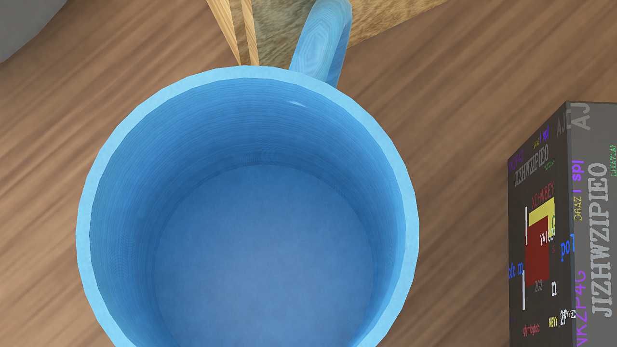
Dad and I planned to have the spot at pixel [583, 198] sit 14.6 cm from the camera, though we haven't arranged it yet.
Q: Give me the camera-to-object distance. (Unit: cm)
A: ~22.3 cm.
